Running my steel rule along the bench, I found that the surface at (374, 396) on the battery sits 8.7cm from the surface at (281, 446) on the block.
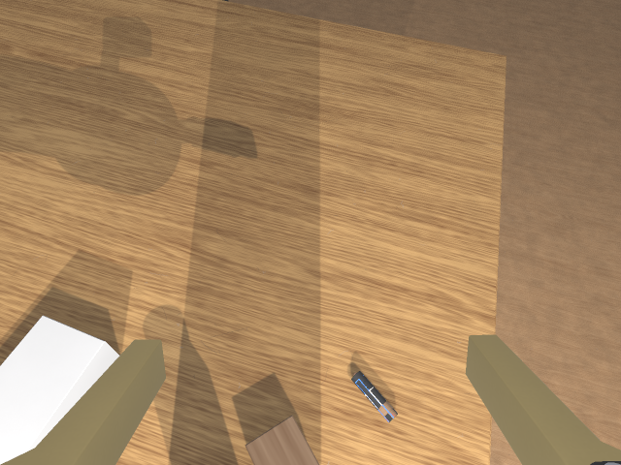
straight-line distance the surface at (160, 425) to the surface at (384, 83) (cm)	51.9
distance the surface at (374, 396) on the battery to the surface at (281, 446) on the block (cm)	8.7
